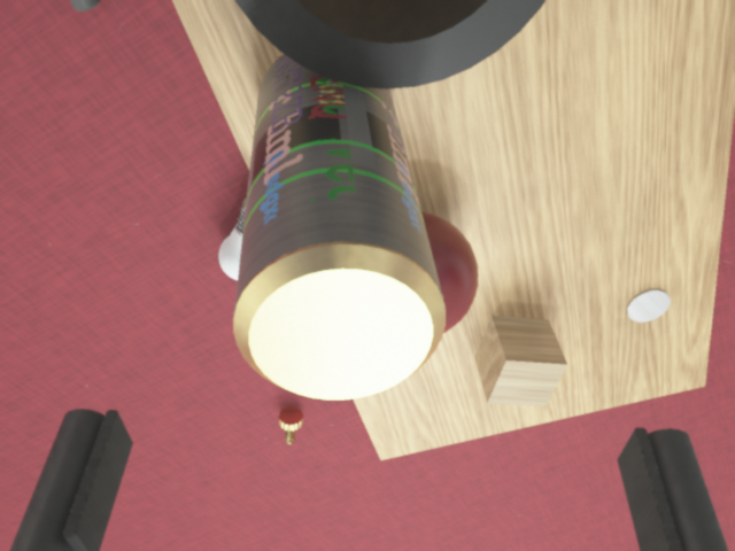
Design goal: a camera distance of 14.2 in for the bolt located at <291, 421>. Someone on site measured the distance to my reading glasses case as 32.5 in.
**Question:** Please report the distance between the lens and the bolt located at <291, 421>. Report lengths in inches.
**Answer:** 14.8 in

